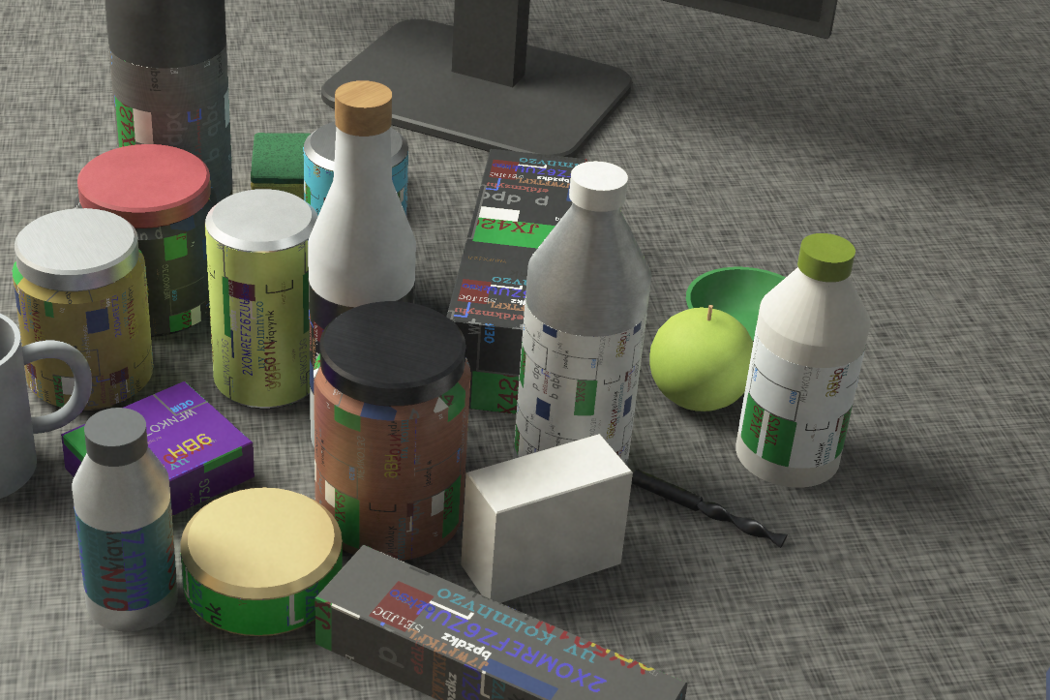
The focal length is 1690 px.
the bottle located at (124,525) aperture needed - 1.9 inches
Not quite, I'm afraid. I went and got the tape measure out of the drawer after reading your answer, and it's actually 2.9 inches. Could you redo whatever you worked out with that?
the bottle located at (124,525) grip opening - 2.9 inches
